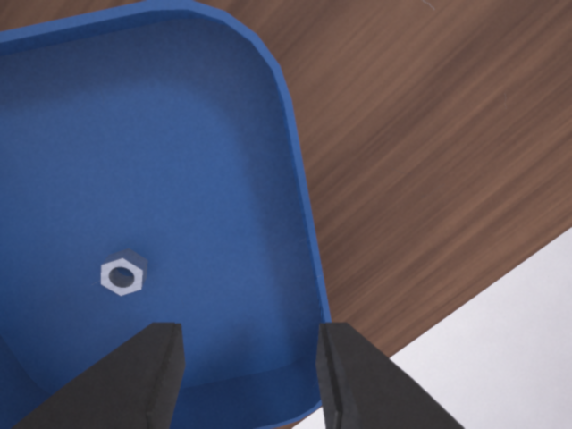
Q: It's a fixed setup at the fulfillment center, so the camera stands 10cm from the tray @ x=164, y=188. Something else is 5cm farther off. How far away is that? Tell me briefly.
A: It works out to 15cm.
